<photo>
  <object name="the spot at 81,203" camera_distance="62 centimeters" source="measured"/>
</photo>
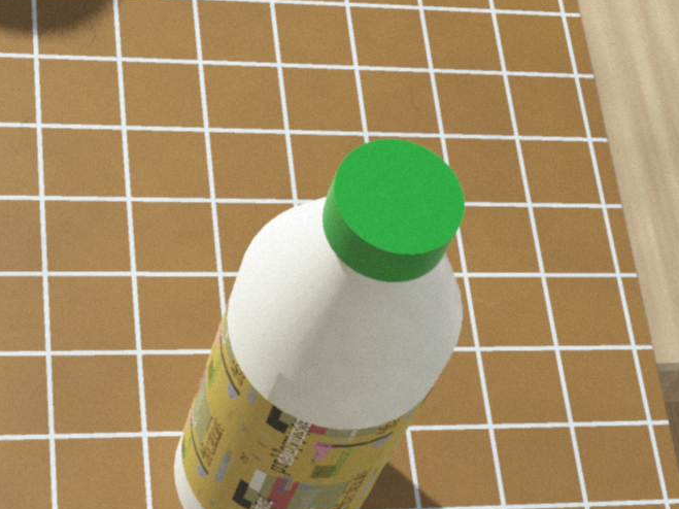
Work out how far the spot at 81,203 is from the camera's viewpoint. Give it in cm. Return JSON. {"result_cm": 62}
